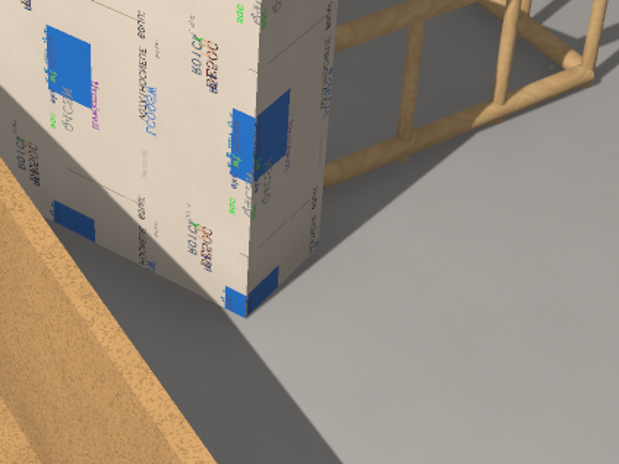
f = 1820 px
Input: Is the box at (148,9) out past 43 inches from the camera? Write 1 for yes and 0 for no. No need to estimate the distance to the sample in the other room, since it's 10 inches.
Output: 0
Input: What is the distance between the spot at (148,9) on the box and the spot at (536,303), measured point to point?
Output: About 9 inches, straight-line.
